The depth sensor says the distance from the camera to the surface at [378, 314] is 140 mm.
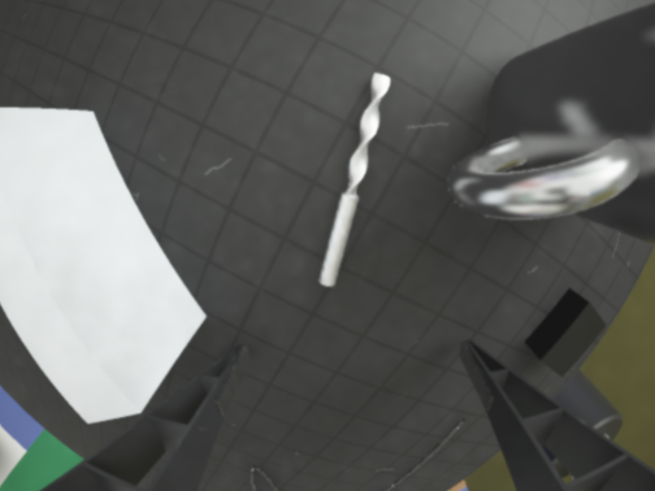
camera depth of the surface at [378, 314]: 140 mm
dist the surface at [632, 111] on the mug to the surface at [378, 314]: 126 mm
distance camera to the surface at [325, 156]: 118 mm
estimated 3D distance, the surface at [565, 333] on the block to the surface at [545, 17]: 162 mm
